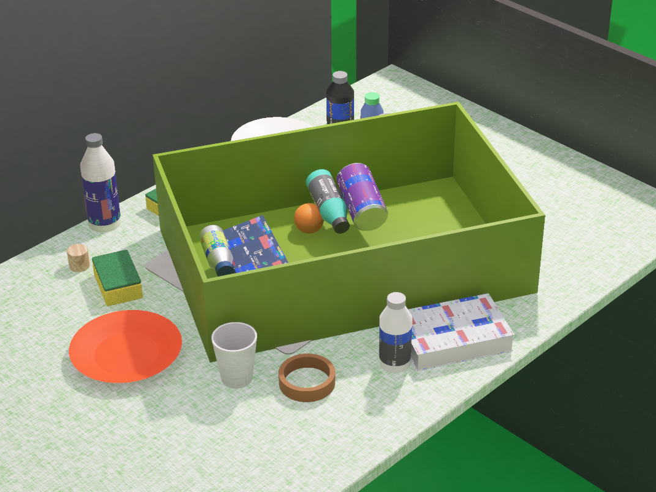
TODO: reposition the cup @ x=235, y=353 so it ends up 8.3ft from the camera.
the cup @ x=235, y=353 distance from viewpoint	7.4ft
